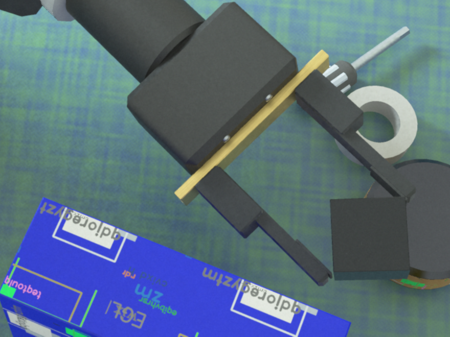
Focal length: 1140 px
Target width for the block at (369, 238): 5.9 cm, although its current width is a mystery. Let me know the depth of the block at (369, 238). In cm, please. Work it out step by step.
True span ≈ 4.0 cm
Endpoints: (332, 240), (407, 237)
Span in the image = √((407 - 332)² + (240 - 237)²) = 75 px
Distance = focal length × true span / span in the image = 1140 × 4.0 / 75 = 60.8 cm
